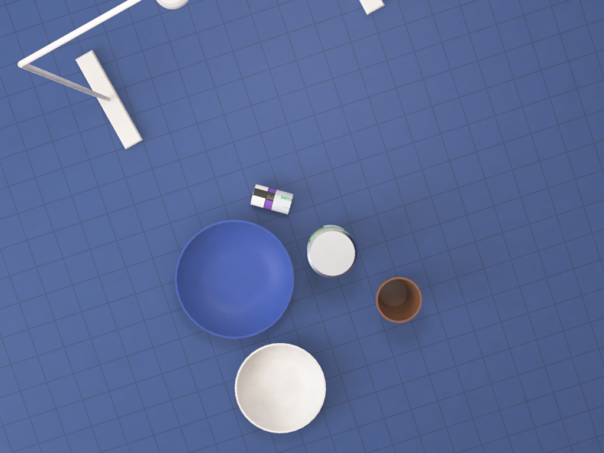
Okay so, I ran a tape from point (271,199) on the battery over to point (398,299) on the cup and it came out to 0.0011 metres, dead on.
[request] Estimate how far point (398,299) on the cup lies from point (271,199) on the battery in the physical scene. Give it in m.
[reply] I think there's been a mix-up: it looks like 0.26 metres, not 0.0011 metres.
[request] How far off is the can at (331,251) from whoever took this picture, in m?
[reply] 1.34 metres
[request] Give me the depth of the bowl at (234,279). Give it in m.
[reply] 1.45 metres
